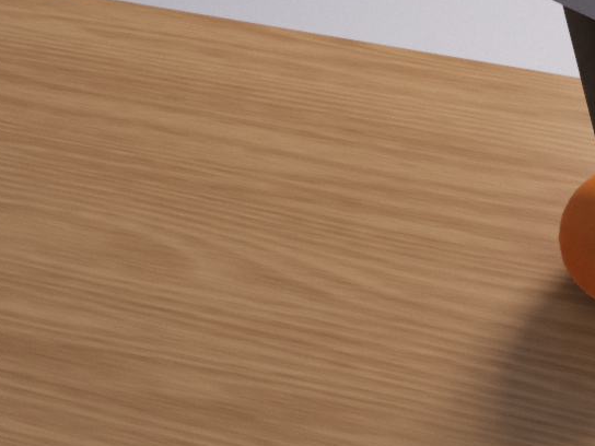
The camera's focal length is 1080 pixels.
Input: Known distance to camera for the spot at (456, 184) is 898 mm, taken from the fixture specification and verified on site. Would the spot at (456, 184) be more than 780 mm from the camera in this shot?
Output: yes
